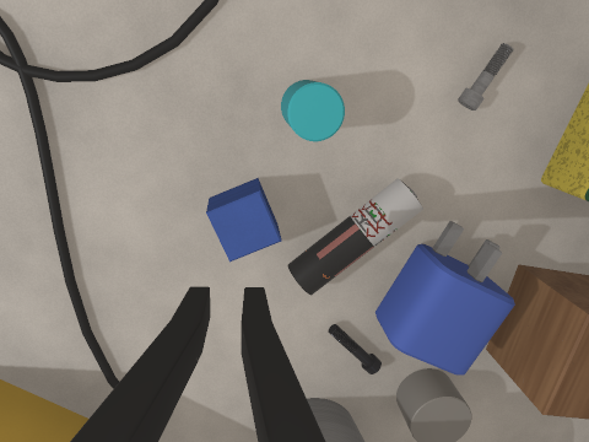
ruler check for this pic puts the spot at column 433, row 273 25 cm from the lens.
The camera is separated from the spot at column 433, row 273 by 25 cm.
